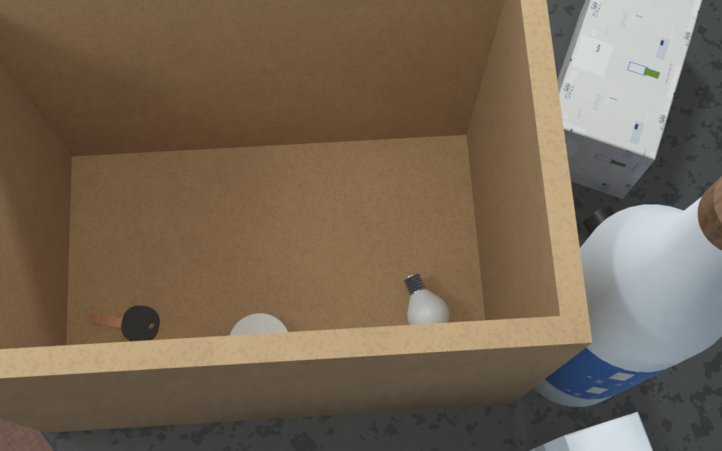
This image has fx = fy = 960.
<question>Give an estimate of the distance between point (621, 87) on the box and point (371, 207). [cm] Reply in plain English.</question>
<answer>My estimate is 18.2 cm.</answer>
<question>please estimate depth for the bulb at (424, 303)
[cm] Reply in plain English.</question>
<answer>It's 61.4 cm away.</answer>
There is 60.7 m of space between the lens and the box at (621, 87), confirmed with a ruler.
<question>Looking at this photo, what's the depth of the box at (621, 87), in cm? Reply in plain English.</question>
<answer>About 60.7 cm, going by the photo. Is 60.7 m a typo?</answer>
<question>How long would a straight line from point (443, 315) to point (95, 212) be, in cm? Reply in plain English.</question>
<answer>roughly 24.6 cm</answer>
